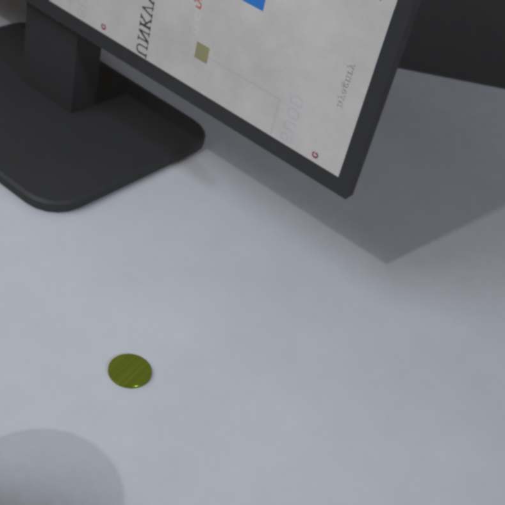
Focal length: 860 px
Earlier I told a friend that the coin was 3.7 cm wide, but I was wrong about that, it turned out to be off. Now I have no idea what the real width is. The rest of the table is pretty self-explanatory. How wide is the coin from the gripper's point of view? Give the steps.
Depth ≈ 47.6 cm
Edges: (107, 371), (151, 371)
Span in pixels = 151 - 107 = 44 px
Real span = depth · span in pixels / focal length = 47.6 · 44 / 860 = 2.4 cm
